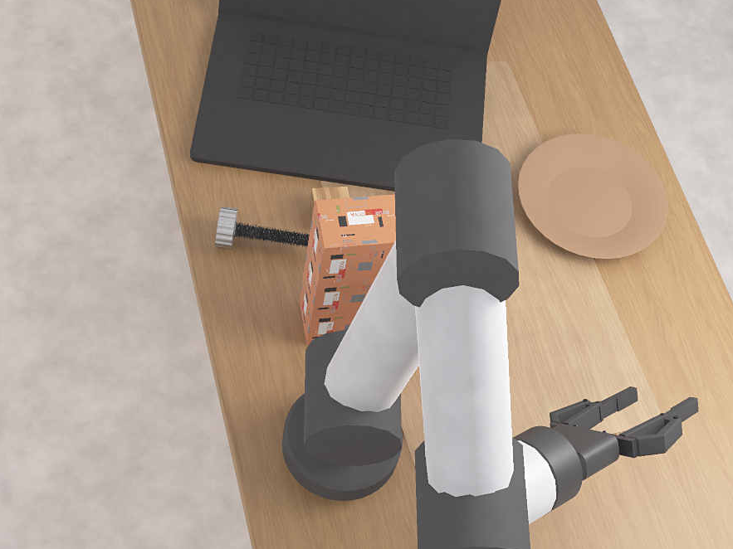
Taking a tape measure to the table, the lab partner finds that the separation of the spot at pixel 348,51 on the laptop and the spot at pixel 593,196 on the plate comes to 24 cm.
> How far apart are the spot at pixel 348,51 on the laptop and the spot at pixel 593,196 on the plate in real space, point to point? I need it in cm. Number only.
24
